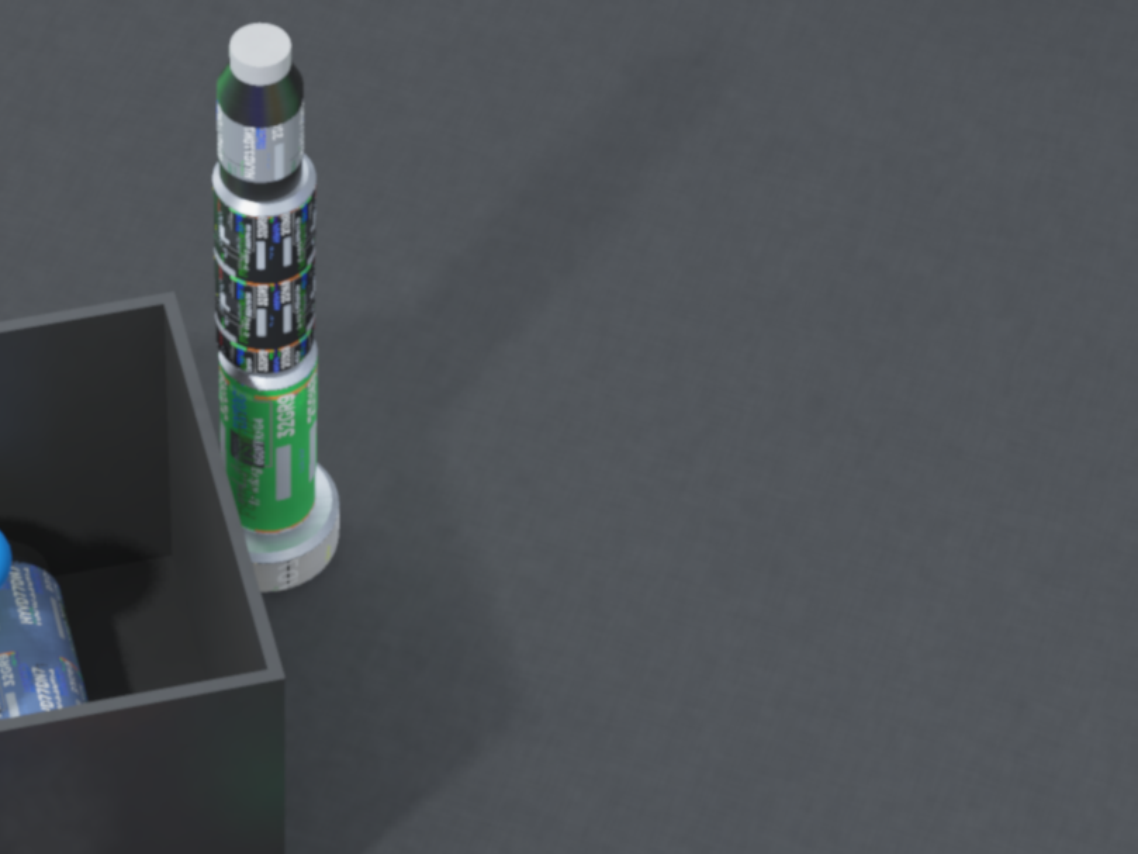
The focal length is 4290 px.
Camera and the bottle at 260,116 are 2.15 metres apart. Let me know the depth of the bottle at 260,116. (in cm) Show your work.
Distance = 215.0 cm (given)
So the depth is 215.0 cm.
